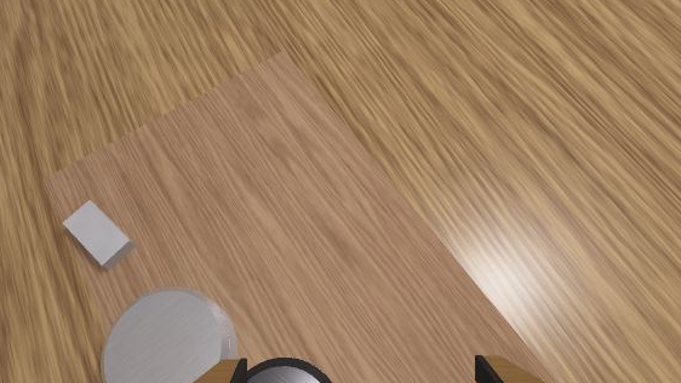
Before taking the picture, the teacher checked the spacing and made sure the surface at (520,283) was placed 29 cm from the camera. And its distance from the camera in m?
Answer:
0.29
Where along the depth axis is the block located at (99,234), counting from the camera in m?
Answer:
0.294
